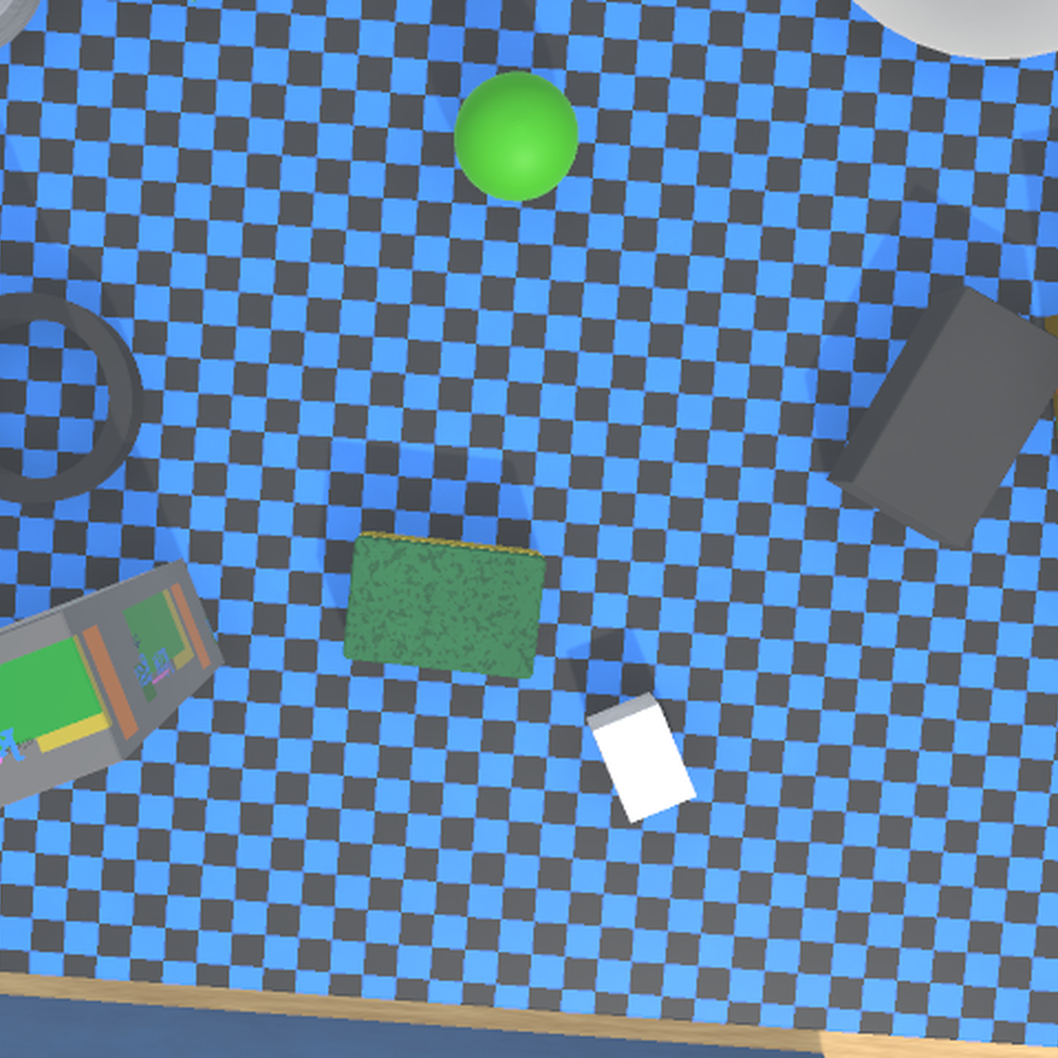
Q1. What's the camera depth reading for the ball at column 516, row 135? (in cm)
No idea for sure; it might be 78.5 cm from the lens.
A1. Approximately 59.2 cm

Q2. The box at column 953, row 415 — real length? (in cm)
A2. Approximately 10.6 cm

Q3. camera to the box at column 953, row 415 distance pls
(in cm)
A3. Approximately 61.2 cm

